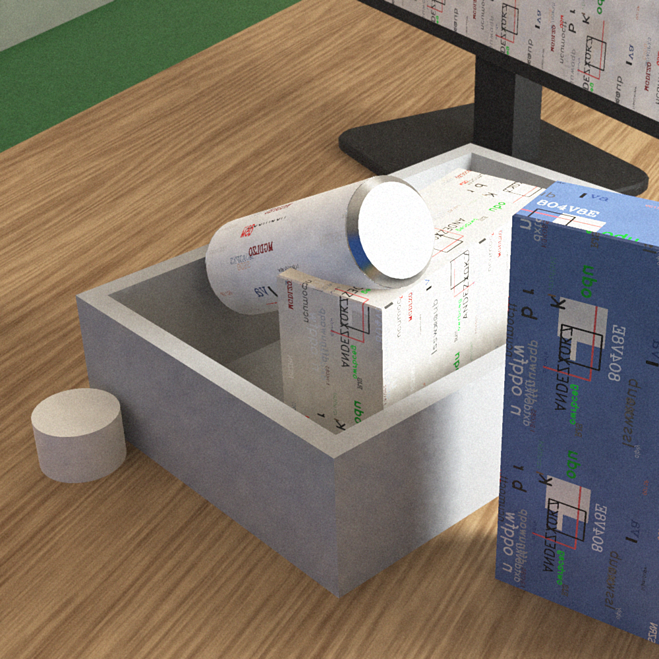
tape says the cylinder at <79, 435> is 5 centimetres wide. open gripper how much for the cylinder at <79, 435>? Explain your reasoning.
Actual size = 5.0 cm (your figure)
So the width is 5.0 cm.
